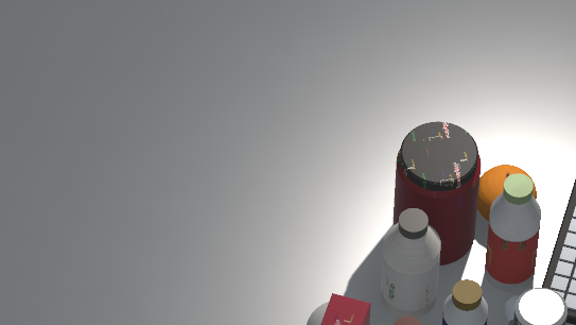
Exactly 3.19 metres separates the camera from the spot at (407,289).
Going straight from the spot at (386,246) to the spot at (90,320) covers 0.28 metres.
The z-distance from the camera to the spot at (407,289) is 3.19 metres.
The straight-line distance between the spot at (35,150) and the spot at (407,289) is 0.39 metres.
